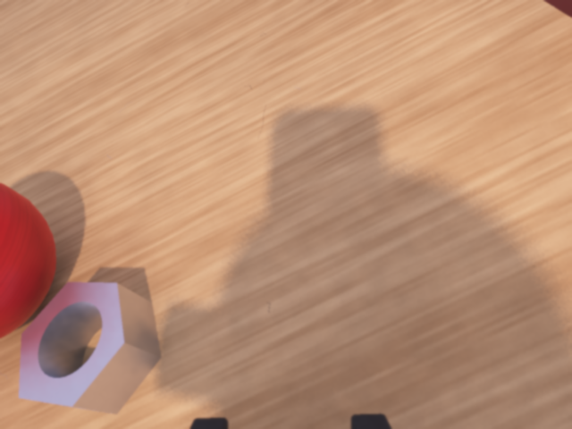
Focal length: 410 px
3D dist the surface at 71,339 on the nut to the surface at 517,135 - 173 millimeters
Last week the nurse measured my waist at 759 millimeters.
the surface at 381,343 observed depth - 121 millimeters
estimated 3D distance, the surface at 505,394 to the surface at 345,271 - 55 millimeters
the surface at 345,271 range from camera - 137 millimeters
